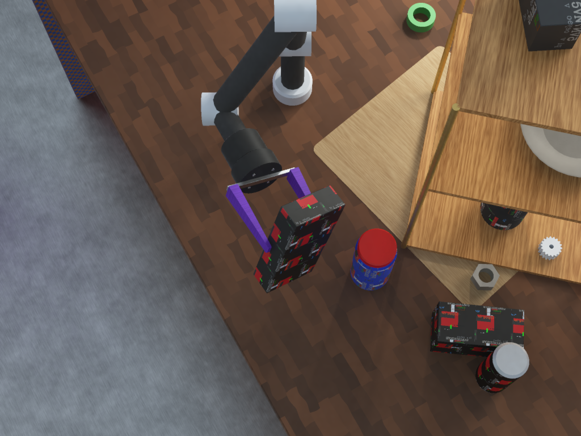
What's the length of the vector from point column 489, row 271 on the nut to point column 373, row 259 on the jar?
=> ~23 cm
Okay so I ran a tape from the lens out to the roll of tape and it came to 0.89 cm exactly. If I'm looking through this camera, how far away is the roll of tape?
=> That 0.89 cm doesn't fit this picture. I'd estimate 165 cm.
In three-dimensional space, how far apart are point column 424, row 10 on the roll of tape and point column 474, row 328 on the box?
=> ~61 cm
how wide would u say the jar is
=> ~6 cm
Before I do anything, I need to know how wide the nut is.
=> ~4 cm
